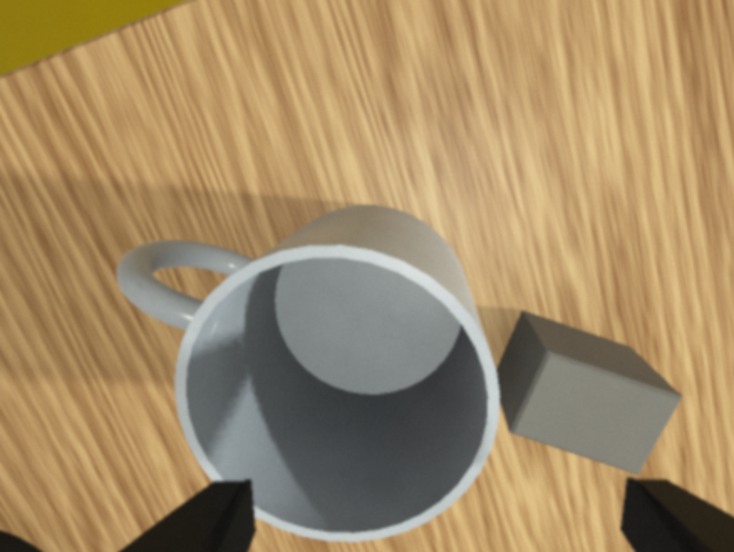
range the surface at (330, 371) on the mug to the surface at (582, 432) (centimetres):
10.8
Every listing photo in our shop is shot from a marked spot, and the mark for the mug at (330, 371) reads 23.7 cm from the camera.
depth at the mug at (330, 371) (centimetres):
23.7
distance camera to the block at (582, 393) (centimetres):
17.9
